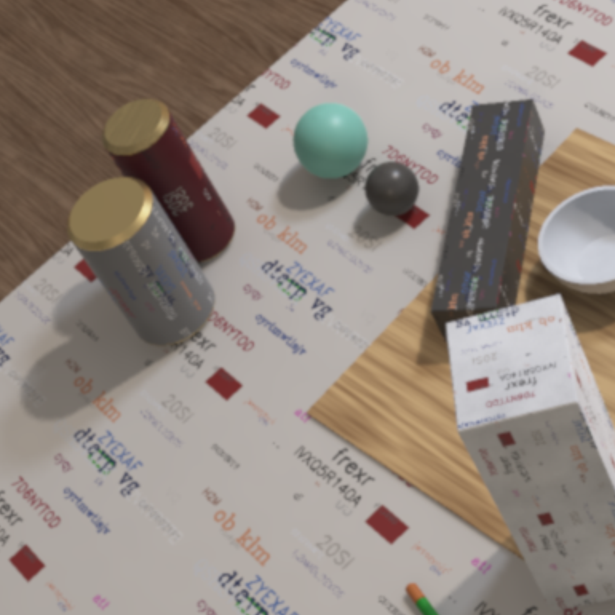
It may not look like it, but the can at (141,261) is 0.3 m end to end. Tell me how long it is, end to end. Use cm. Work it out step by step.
Actual size ≈ 30.0 cm (from the question)
No estimate is needed, so the answer is 30.0 cm.
